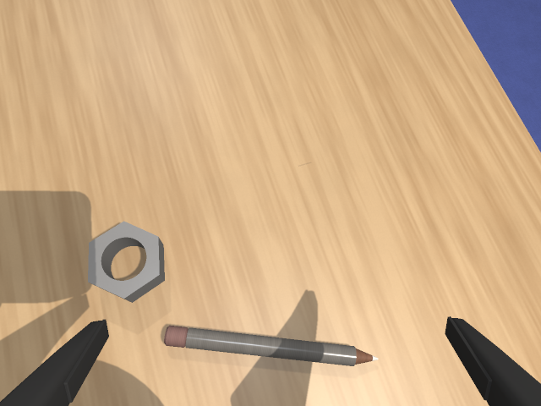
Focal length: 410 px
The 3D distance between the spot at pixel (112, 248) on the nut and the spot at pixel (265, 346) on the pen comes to 88 mm.
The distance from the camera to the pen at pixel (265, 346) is 193 mm.
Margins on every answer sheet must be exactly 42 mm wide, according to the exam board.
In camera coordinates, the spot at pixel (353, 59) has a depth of 267 mm.
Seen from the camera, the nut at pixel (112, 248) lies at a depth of 201 mm.
